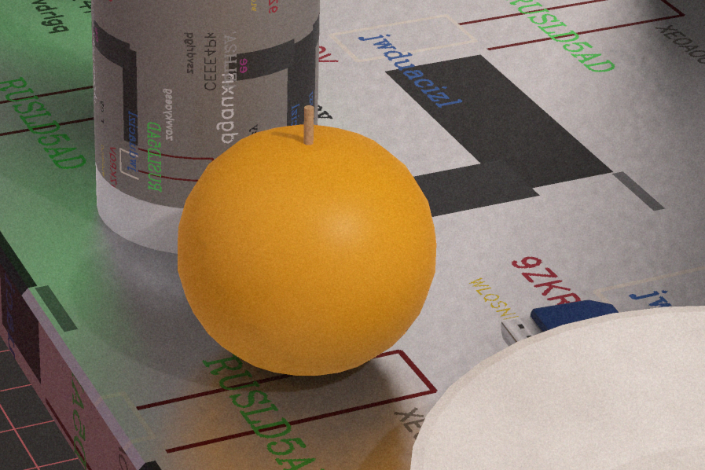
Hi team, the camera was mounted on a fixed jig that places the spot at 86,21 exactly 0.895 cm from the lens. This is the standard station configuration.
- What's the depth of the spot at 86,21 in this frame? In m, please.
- That 0.895 cm doesn't fit this picture. I'd estimate 0.895 m.
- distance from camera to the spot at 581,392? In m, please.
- About 0.671 m
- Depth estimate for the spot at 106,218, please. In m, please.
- About 0.77 m
